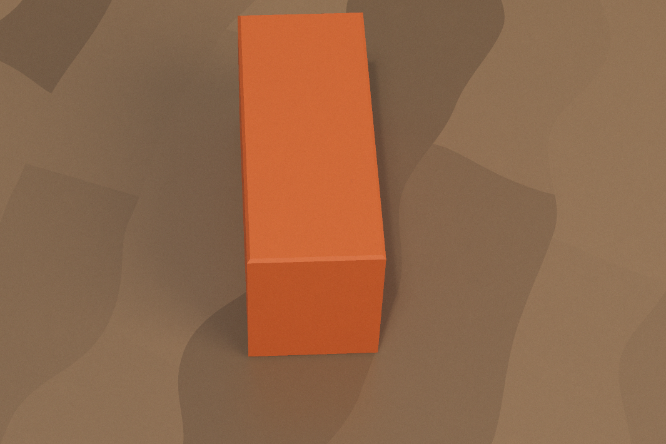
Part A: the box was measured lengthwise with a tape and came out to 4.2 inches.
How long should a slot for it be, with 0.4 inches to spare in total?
4.6 inches

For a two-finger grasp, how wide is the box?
1.6 inches

